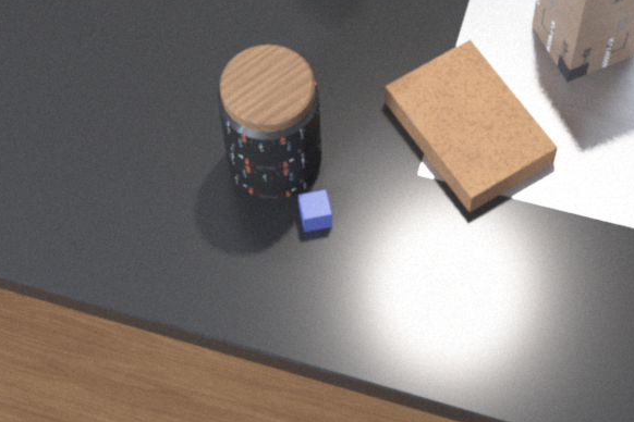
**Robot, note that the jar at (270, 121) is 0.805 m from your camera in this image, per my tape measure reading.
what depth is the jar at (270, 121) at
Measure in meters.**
0.805 m

